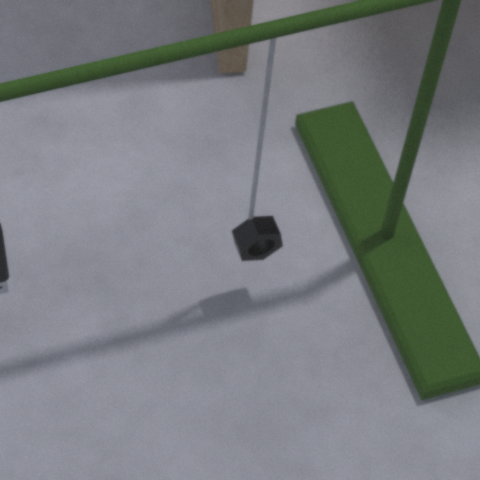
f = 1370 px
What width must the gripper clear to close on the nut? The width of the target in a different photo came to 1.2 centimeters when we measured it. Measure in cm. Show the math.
Distance from the camera ≈ 59.0 cm
Endpoints: (236, 247), (278, 229)
Apparent size = sqrt((278 - 236)^2 + (247 - 229)^2) = 46 px
Actual size = distance from the camera * apparent size / focal length = 59.0 * 46 / 1370 = 2.0 cm
